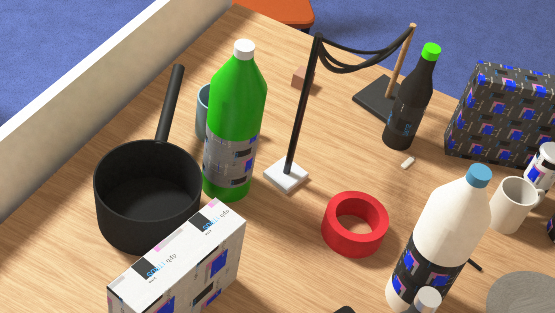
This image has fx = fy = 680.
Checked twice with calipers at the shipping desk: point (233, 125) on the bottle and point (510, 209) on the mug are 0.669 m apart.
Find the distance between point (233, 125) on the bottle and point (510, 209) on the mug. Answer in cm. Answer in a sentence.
The straight-line distance between point (233, 125) on the bottle and point (510, 209) on the mug is 66.9 cm.
